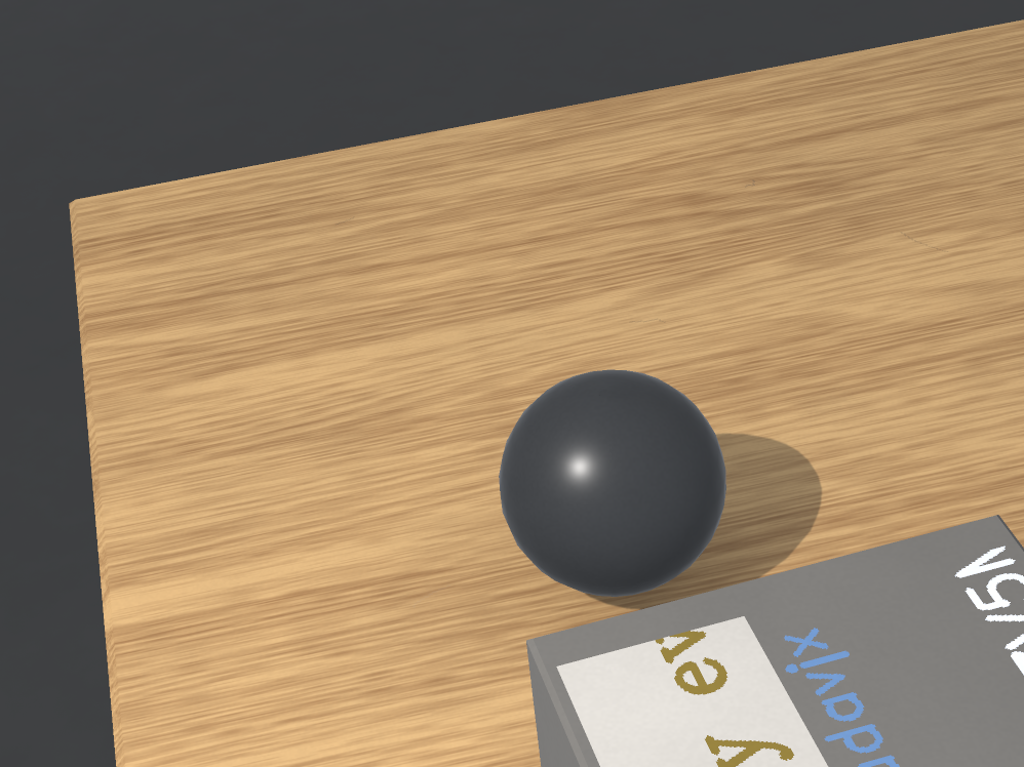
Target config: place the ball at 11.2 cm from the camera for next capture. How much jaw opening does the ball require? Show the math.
Depth ≈ 38.1 cm
Endpoints: (500, 483), (725, 483)
Apparent size = 725 - 500 = 225 px
Focal length ≈ 2060 px
True size = depth * apparent size / focal length = 38.1 * 225 / 2060 = 4.2 cm
